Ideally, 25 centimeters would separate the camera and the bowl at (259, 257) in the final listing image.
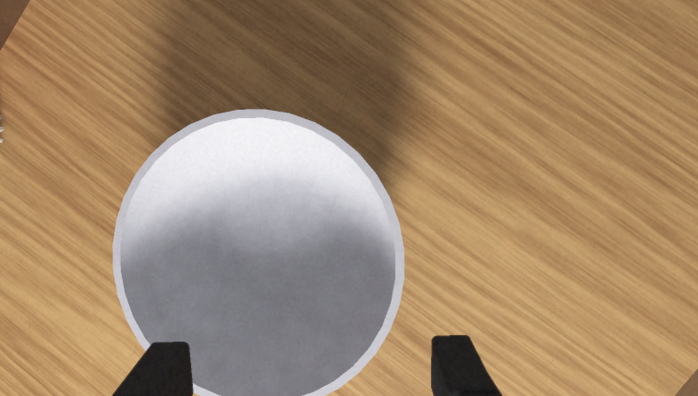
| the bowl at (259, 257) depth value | 21.1 centimeters |
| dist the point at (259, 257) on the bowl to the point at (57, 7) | 14 centimeters |
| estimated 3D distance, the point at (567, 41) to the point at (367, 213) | 9.9 centimeters |
